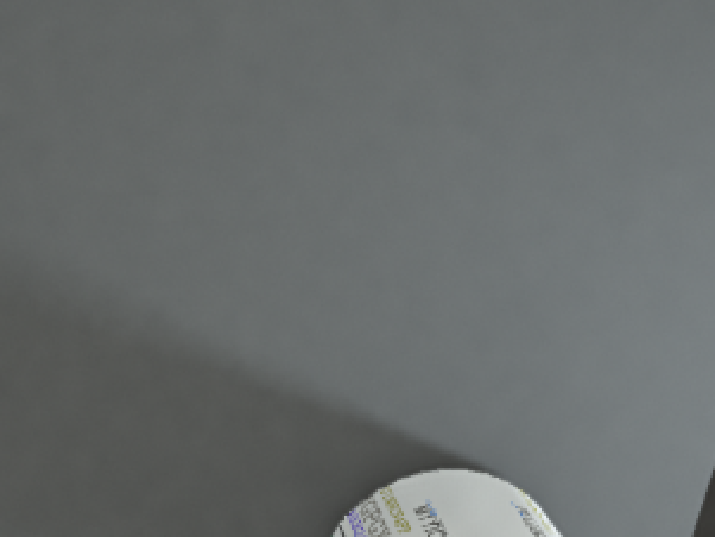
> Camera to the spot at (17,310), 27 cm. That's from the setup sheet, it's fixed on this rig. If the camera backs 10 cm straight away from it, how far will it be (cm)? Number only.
37
